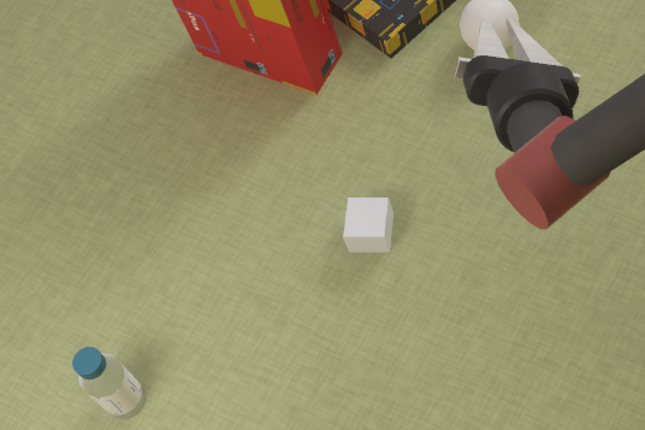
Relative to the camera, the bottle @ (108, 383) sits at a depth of 1.21 m.
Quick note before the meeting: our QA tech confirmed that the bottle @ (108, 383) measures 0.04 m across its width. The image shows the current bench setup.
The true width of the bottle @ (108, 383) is 0.04 m.
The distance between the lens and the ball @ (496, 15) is 1.28 m.
